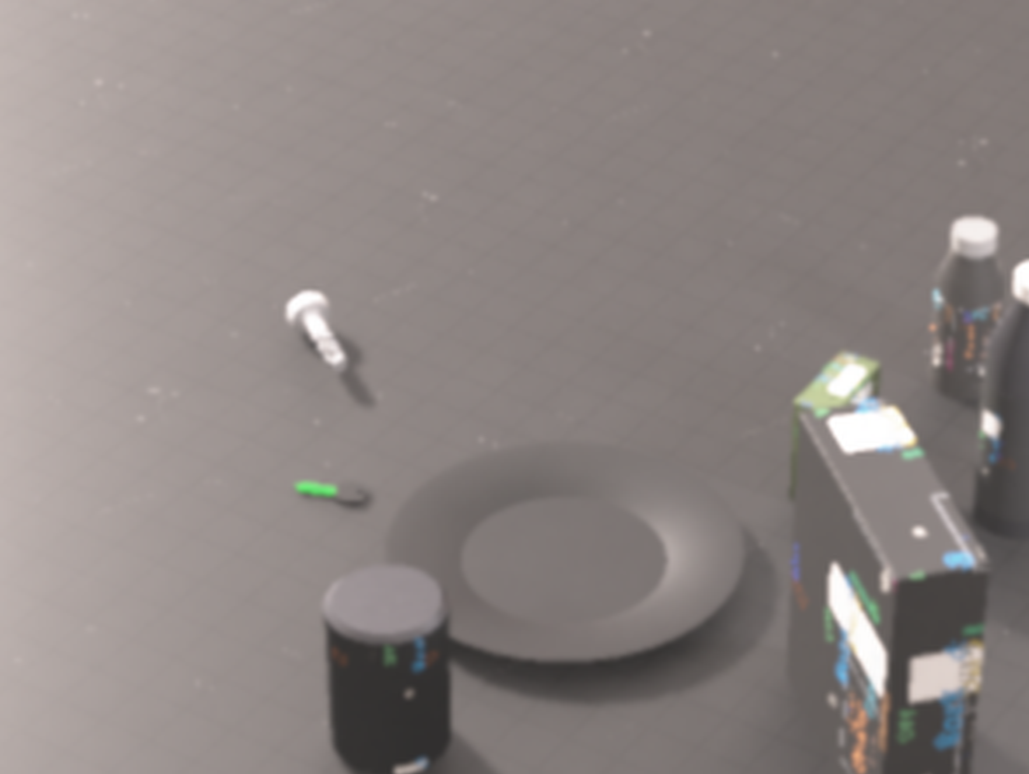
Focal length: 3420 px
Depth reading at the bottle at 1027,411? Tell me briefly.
The bottle at 1027,411 has a depth from the camera of 2.21 metres.
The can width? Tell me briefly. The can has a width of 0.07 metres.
The physical width of the can comes out to 0.07 metres.
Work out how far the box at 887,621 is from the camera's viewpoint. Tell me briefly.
In camera coordinates, the box at 887,621 has a depth of 1.87 metres.
